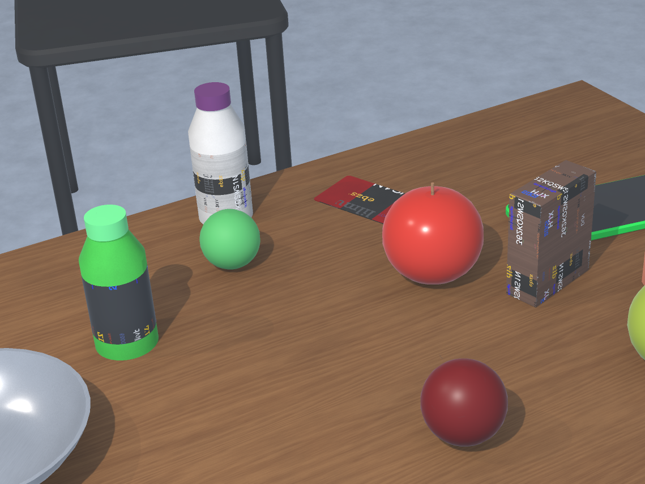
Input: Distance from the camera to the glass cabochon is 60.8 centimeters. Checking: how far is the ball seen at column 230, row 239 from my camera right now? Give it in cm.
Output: 95.3 centimeters
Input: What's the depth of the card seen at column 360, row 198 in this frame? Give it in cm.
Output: 107.3 centimeters
